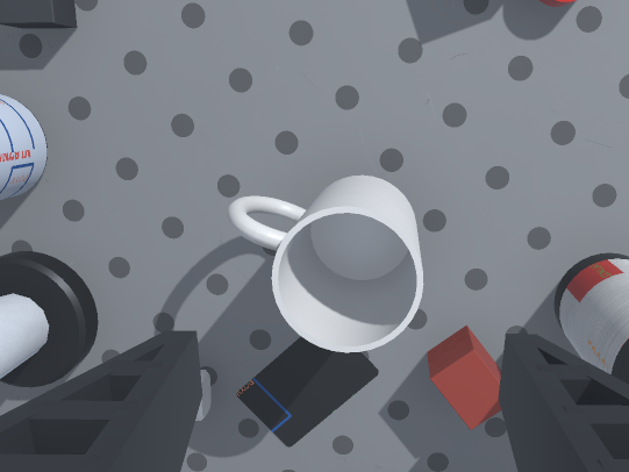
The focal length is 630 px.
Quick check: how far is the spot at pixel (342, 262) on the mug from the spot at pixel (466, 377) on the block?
About 10.4 centimetres.
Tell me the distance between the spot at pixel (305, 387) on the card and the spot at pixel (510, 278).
Looks like 15.5 centimetres.
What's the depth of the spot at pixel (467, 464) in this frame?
42.8 centimetres or so.
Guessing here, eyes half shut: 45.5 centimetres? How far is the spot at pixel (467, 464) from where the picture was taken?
About 42.8 centimetres.
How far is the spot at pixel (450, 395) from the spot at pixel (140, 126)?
About 25.4 centimetres apart.
